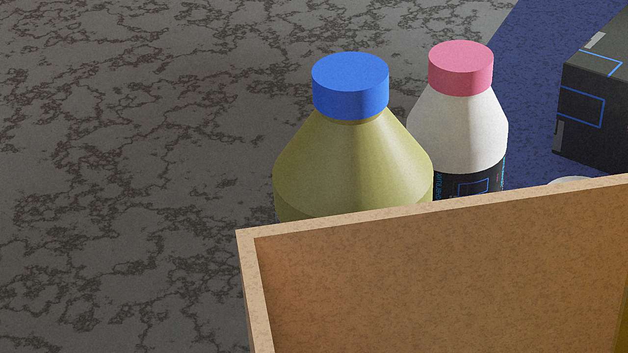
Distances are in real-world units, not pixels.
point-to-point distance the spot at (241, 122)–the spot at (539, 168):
1291 mm.
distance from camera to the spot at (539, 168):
571 mm.
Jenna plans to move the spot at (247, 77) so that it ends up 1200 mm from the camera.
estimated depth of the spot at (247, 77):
1962 mm.
